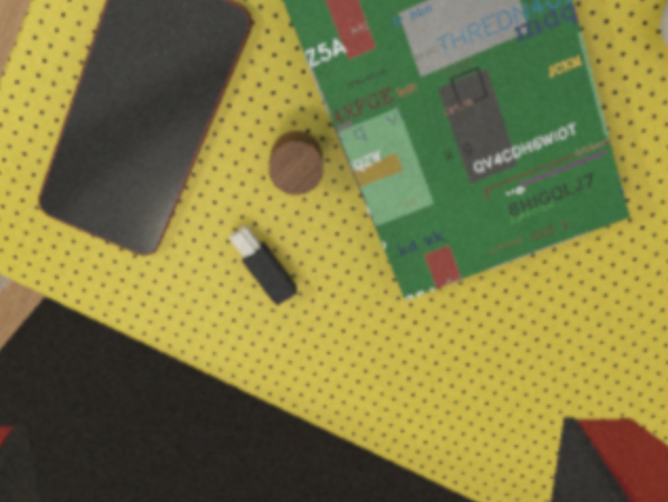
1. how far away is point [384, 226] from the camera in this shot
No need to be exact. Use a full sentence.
The z-distance from the camera to point [384, 226] is 0.37m.
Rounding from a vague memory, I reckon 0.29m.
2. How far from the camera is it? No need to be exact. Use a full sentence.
The depth at point [384, 226] is 0.37m.
